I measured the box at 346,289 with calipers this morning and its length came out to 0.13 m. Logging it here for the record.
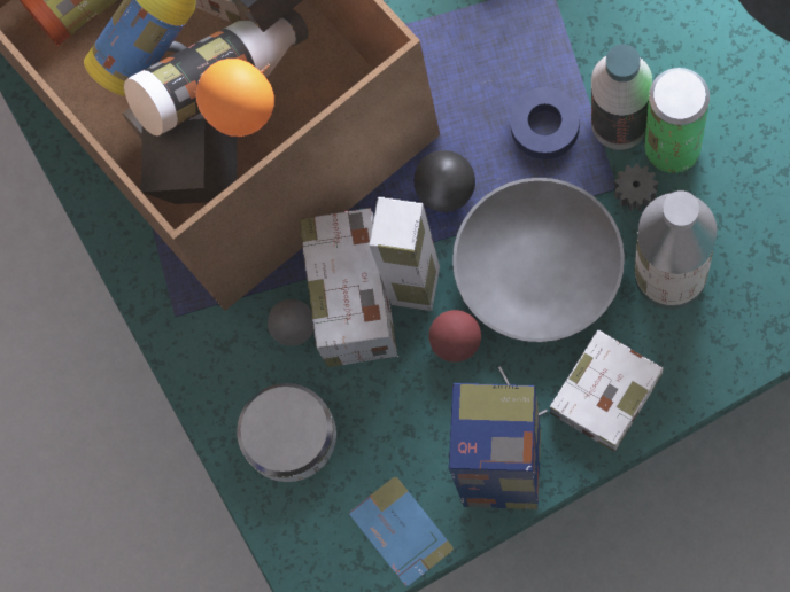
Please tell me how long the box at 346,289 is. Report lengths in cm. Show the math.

Real size = 13.0 cm (from the question)
No estimate is needed, so the answer is 13.0 cm.
